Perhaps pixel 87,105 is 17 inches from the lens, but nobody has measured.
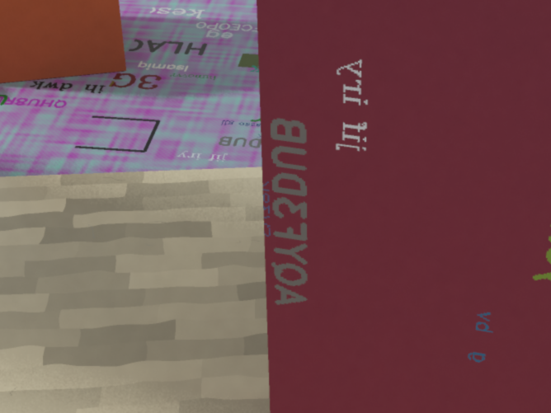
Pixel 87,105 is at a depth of 17.9 inches.
